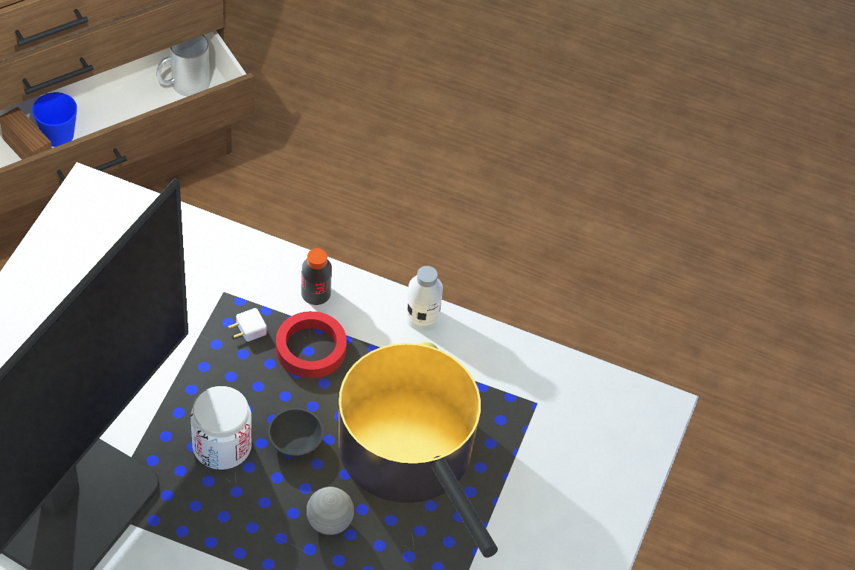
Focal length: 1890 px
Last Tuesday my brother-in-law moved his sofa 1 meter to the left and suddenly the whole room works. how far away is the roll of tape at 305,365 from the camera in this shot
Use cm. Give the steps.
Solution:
Actual size ≈ 10.3 cm
Edge pixels: (276, 344), (345, 344)
Size in pixels = 345 − 276 = 69 px
Depth = focal length × actual size / size in pixels = 1890 × 10.3 / 69 = 282.1 cm
